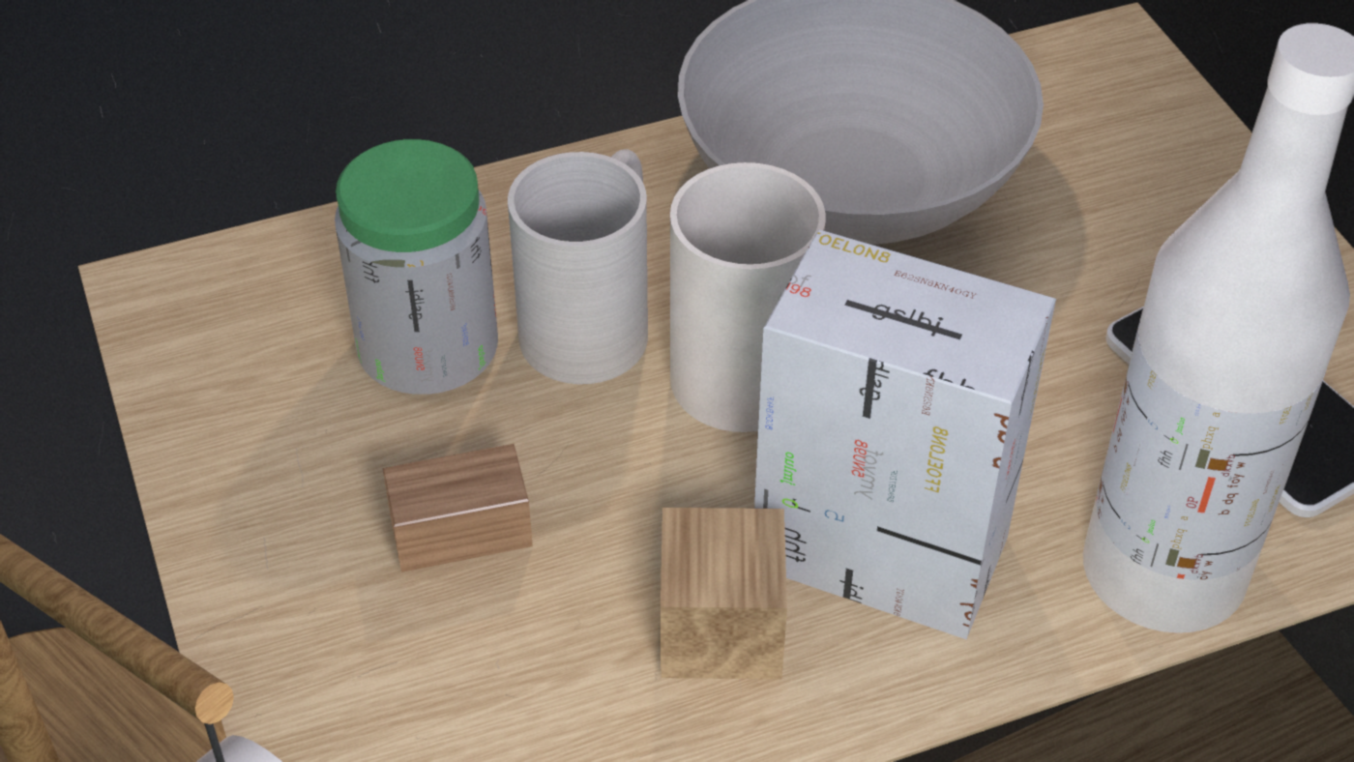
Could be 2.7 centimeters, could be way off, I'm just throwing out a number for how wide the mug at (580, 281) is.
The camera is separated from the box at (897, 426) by 81.9 centimeters.
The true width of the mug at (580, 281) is 6.4 centimeters.
